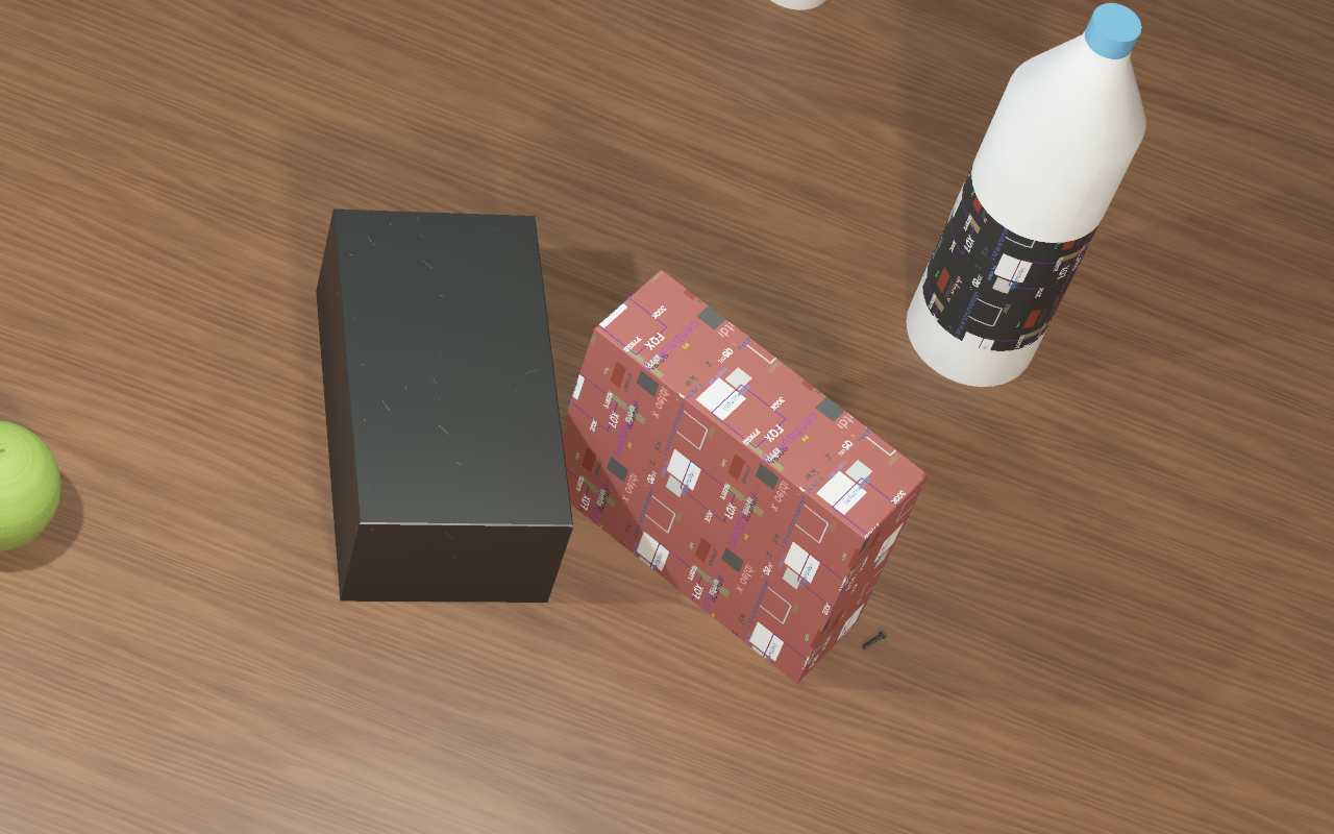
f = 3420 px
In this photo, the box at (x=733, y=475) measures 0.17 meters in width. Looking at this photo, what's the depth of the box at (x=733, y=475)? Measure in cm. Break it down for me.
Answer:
Physical size = 17.0 cm (from the question)
Opposite edges: (583, 364), (873, 587)
Size in the image = √((873 − 583)² + (587 − 364)²) = 366 px
Depth = focal length × physical size / size in the image = 3420 × 17.0 / 366 = 158.9 cm
